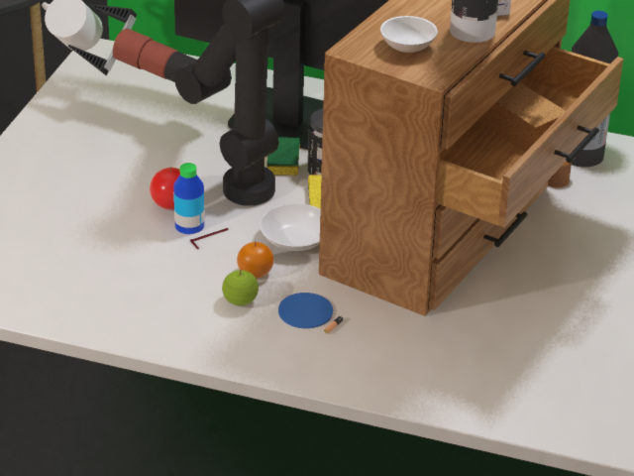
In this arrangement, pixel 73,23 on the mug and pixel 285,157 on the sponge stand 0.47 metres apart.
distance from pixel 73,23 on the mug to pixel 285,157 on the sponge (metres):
0.47
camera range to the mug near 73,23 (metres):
3.33
